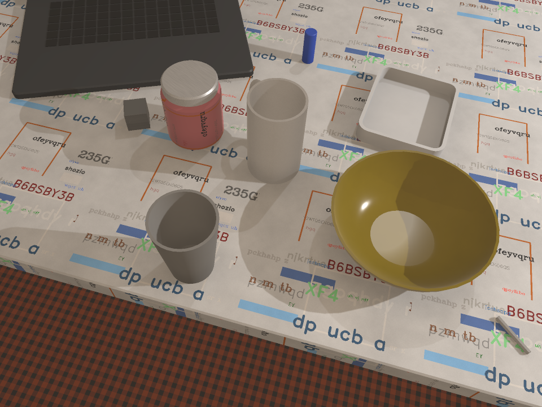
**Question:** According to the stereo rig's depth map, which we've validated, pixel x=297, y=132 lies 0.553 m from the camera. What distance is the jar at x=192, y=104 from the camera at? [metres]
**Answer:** 0.575

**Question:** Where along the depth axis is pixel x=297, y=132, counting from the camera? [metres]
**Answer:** 0.553

